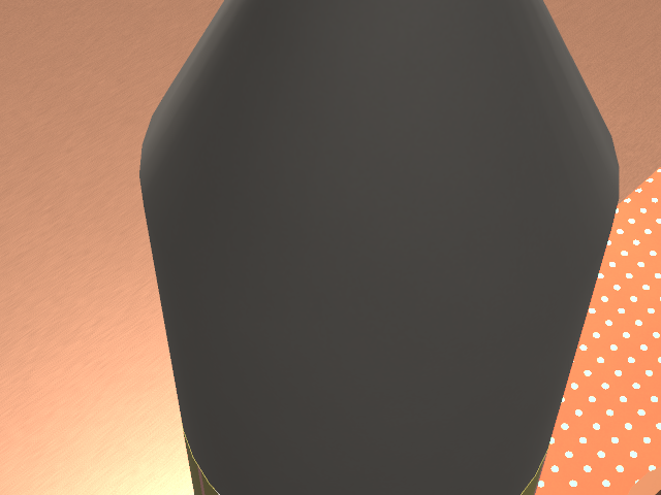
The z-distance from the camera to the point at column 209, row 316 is 20.6 centimetres.
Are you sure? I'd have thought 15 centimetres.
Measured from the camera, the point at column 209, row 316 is 20.6 centimetres away.
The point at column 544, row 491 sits 43.6 centimetres from the camera.
